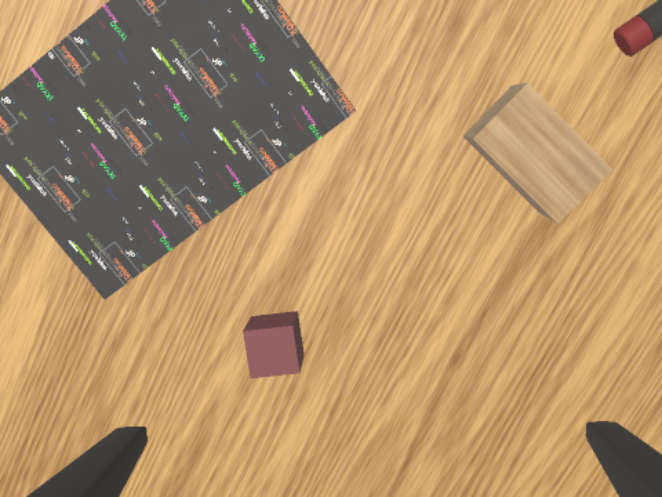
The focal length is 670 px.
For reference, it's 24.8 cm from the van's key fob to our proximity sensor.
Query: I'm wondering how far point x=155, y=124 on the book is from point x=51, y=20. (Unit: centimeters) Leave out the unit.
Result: 8.5
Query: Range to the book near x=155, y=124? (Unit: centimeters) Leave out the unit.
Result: 38.8
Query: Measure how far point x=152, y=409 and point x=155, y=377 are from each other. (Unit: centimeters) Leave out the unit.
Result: 2.2
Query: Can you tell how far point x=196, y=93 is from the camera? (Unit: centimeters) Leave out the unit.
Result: 38.4
